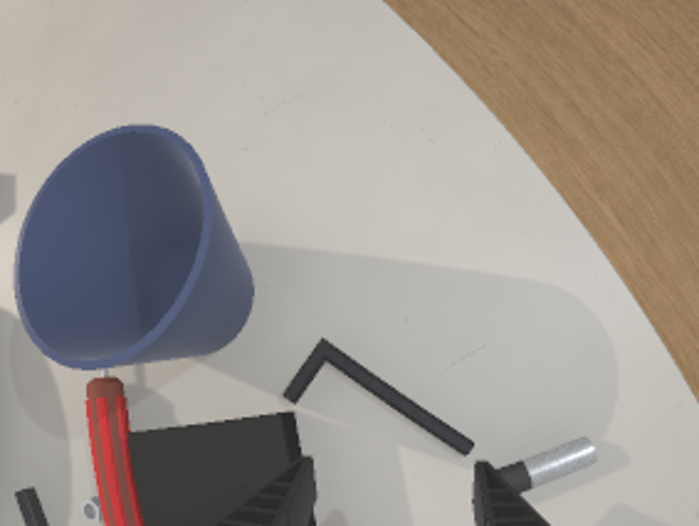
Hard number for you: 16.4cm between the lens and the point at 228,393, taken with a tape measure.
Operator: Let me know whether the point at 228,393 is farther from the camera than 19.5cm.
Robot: no
